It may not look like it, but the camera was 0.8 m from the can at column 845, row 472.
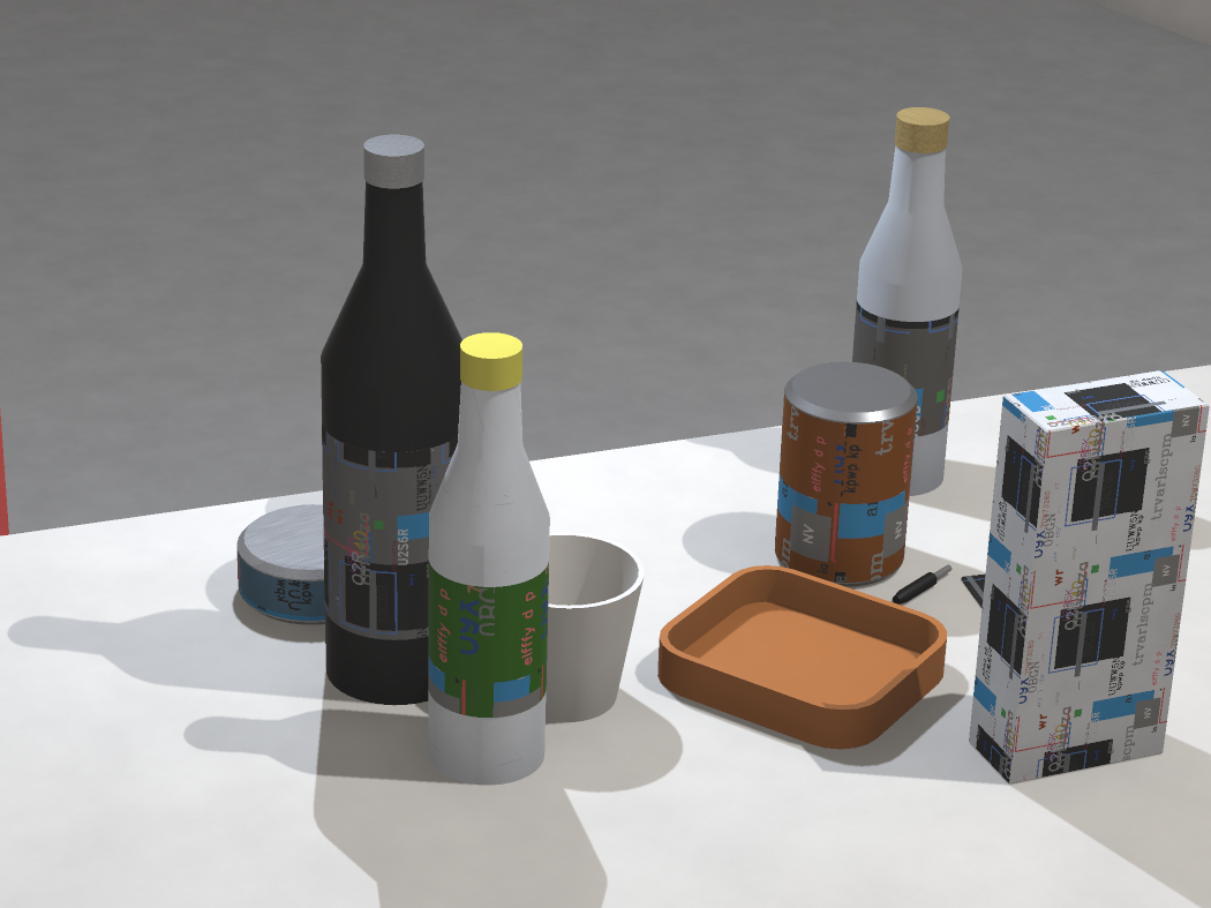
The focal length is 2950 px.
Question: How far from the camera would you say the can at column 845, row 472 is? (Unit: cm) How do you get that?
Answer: Depth = 80.0 cm (from the question)
So the depth is 80.0 cm.
